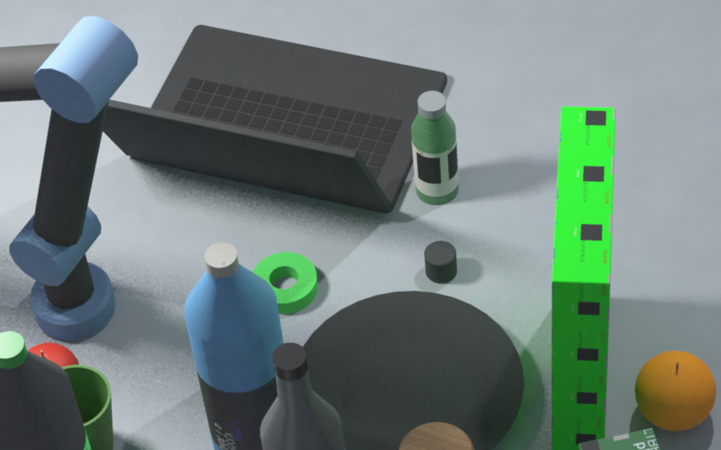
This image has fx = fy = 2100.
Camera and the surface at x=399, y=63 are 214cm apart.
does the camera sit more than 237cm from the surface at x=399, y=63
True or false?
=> false
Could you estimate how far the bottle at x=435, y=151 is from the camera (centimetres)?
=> 197
